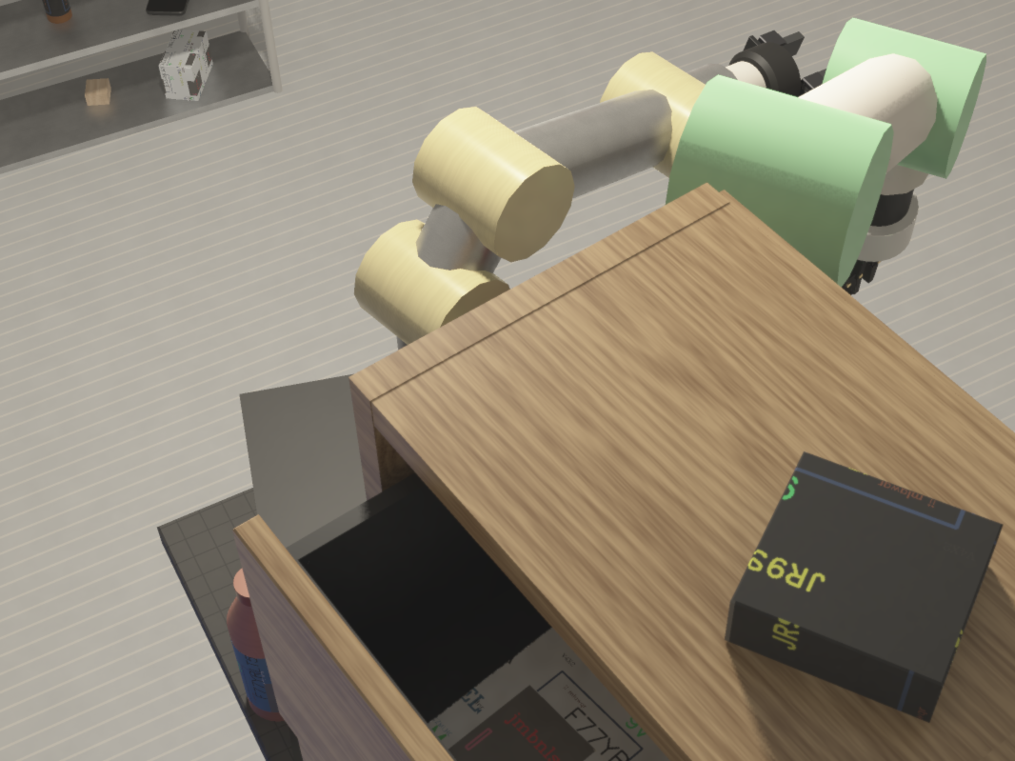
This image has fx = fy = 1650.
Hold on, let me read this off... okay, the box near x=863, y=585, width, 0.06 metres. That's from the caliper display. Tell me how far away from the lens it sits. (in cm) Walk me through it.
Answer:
True span ≈ 6.0 cm (as stated)
Endpoints: (758, 545), (966, 623)
Span in pixels = √((966 - 758)² + (623 - 545)²) = 222 px
Distance from the camera = focal length × true span / span in pixels = 1650 × 6.0 / 222 = 44.6 cm
